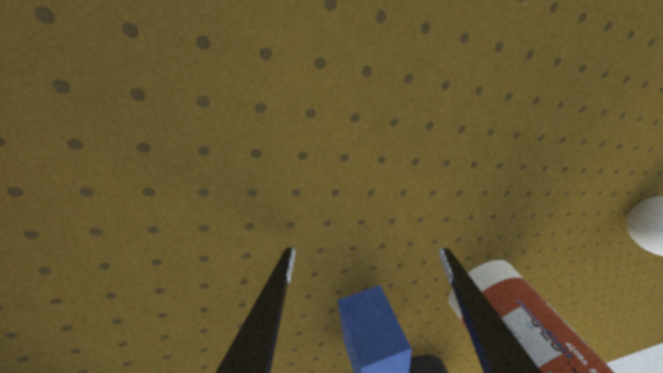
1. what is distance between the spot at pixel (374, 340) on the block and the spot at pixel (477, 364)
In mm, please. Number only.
238
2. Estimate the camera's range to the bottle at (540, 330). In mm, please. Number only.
167
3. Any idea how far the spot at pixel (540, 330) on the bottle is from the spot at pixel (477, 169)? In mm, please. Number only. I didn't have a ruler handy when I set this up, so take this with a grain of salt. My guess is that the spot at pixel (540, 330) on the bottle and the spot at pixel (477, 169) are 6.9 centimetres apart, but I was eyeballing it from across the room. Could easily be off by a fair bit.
101
